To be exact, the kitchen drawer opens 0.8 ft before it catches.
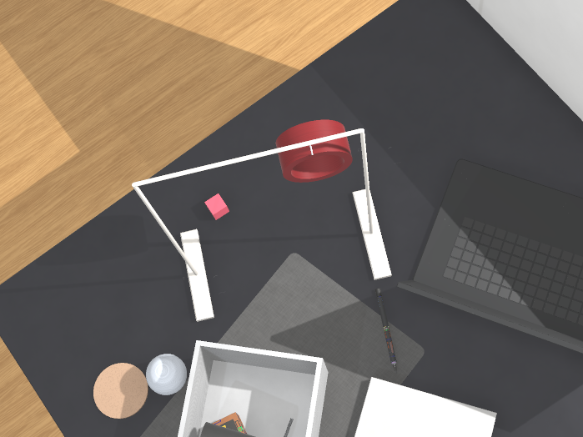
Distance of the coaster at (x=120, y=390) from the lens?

5.6 ft

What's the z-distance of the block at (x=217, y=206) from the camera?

5.8 ft

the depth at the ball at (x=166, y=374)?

5.4 ft

